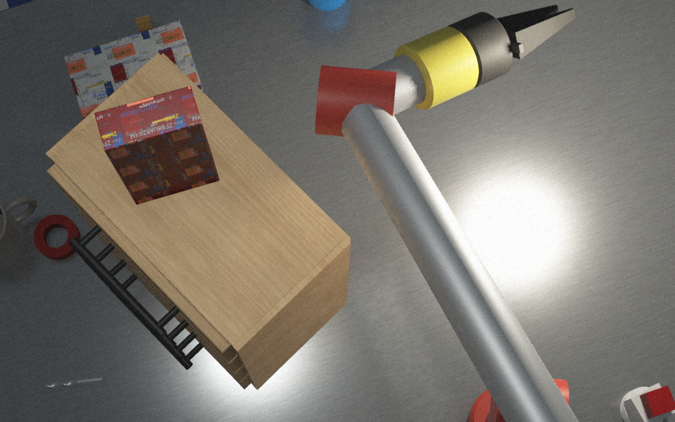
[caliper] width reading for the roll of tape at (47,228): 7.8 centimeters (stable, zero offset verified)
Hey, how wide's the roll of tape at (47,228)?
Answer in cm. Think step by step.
Physical span = 7.8 cm (as stated)
Answer: 7.8 cm
